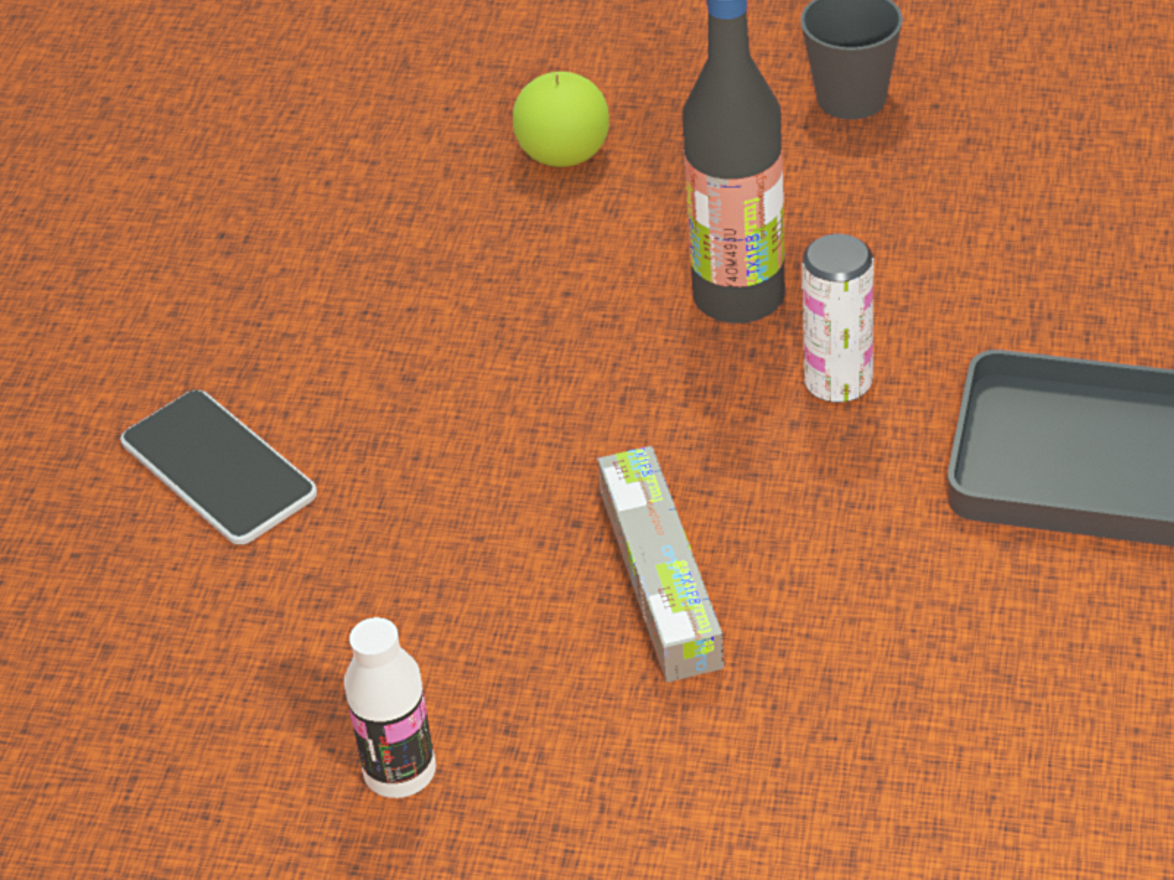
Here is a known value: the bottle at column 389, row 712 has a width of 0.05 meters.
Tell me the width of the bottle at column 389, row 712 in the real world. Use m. 0.05 meters
